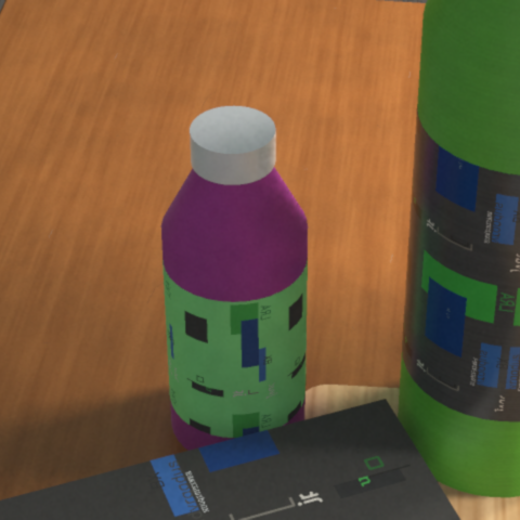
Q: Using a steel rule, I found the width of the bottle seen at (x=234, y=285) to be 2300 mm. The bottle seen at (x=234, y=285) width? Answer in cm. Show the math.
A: 2300 mm can't be right, so I'll go by the picture.
Distance from the camera ~ 60.2 cm
Edge pixels: (164, 278), (307, 278)
Size in the image = 307 - 164 = 143 px
Focal length ~ 1650 px
True size = distance from the camera * size in the image / focal length = 60.2 * 143 / 1650 = 5.2 cm
